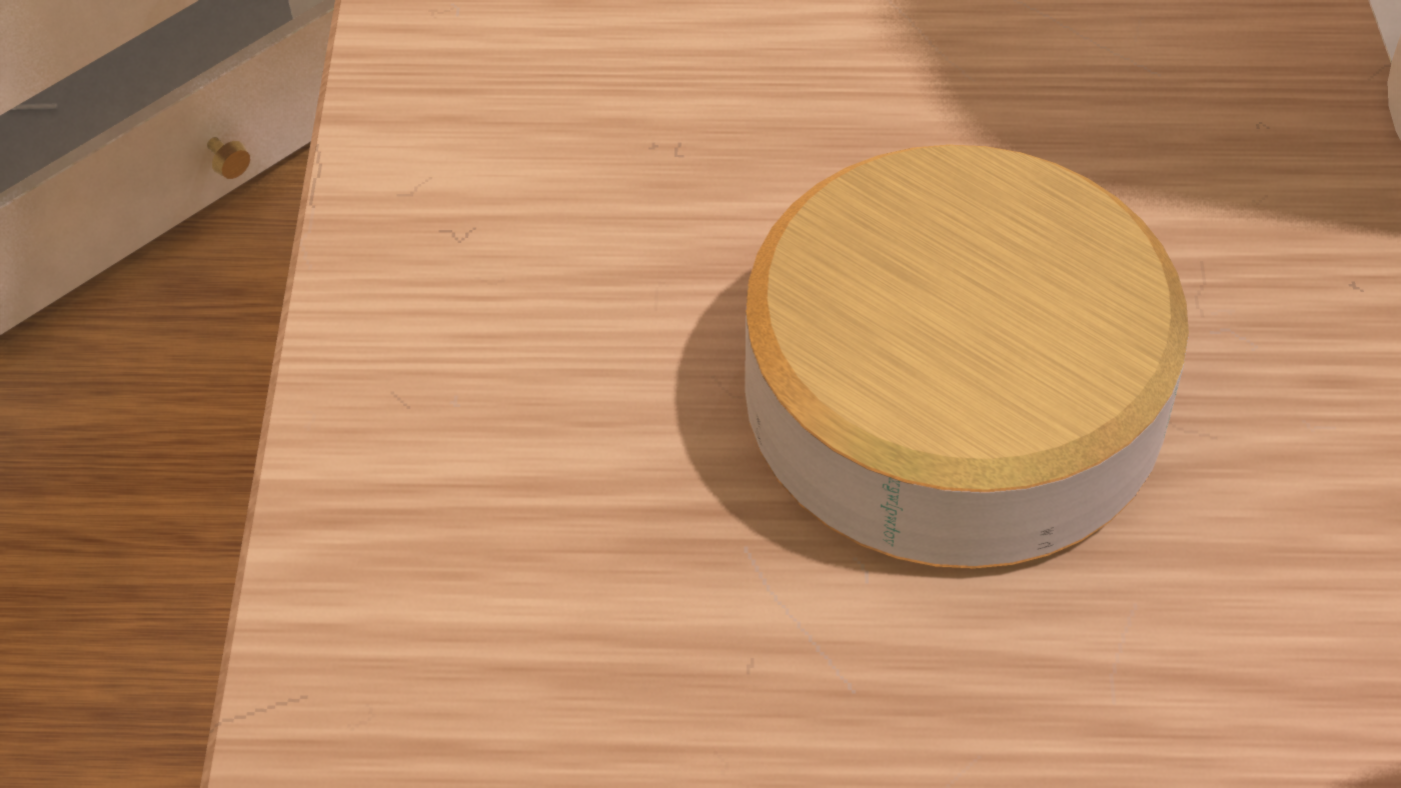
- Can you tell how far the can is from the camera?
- 42.2 centimeters
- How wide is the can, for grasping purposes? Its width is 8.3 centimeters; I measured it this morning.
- 8.3 centimeters
